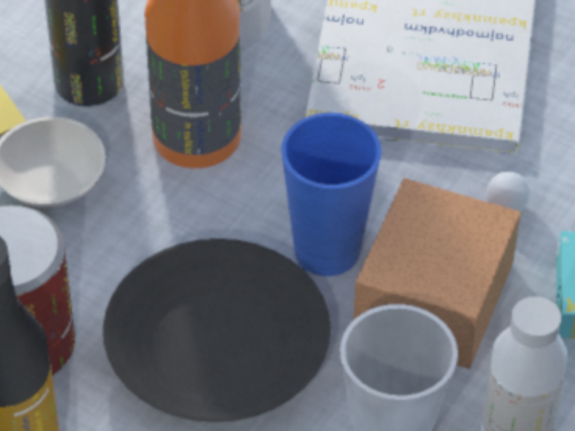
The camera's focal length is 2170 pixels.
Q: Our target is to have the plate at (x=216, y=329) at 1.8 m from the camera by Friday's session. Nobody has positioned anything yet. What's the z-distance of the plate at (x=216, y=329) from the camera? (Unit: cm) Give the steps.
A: Physical span ≈ 15.3 cm
Opposite edges: (104, 330), (329, 330)
Span in pixels = 329 - 104 = 225 px
Distance = focal length × physical span / span in pixels = 2170 × 15.3 / 225 = 147.6 cm
